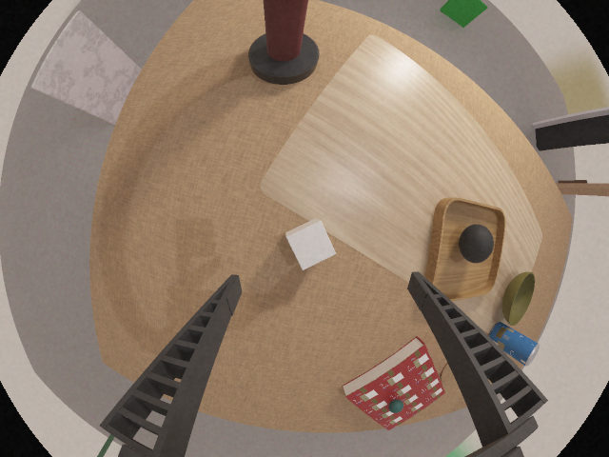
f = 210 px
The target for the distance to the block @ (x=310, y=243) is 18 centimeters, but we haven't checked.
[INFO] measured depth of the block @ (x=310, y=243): 20.7 centimeters.
